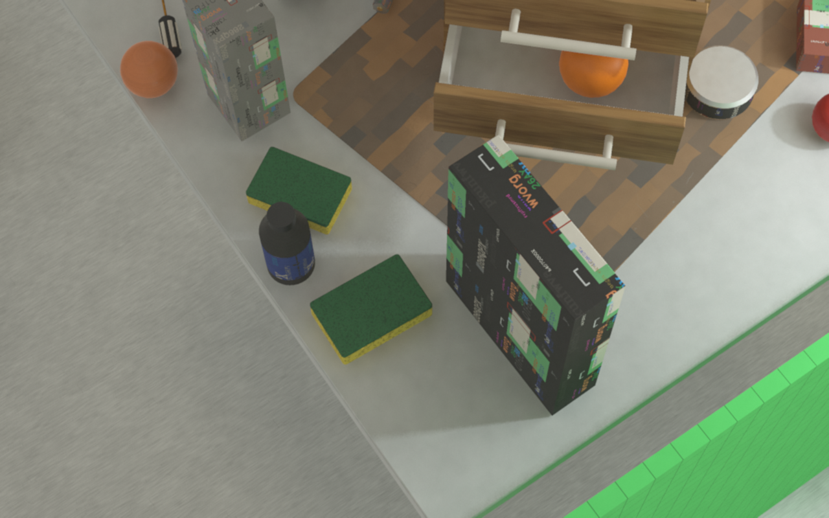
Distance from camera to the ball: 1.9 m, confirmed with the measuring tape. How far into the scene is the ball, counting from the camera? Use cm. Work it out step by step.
Depth: about 190.0 cm (from the question)
So the depth is 190.0 cm.
